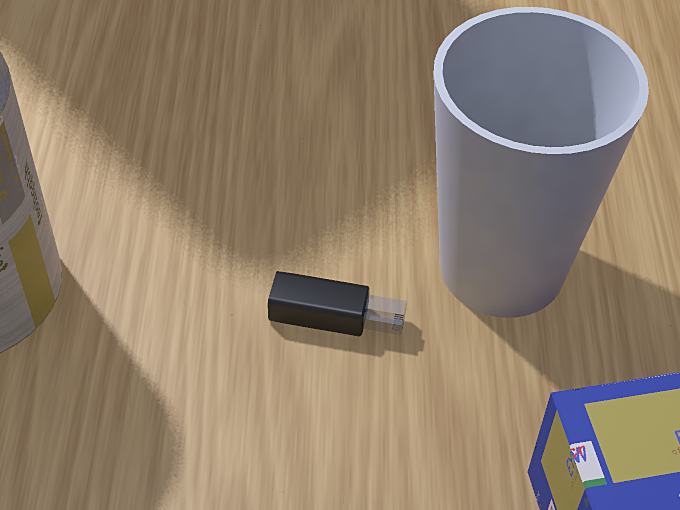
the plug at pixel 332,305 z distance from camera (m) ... 0.438
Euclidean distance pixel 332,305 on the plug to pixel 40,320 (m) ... 0.11
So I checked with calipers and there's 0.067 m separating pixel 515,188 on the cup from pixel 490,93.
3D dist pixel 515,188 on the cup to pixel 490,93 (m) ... 0.067
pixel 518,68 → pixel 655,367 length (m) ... 0.136
